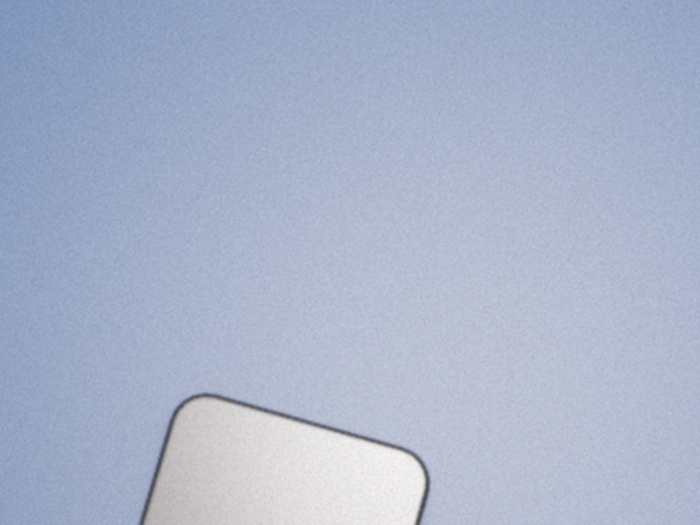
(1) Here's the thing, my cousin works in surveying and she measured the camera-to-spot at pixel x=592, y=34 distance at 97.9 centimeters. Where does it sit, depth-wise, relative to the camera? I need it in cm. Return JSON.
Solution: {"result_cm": 97.9}
